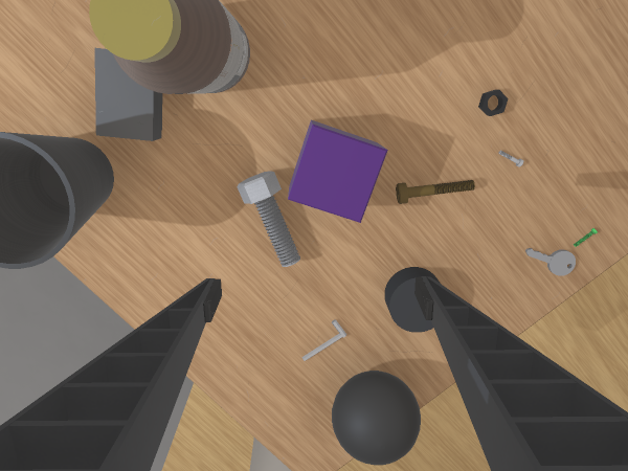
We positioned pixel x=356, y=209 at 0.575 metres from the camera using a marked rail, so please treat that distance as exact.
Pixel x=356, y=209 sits 0.575 metres from the camera.
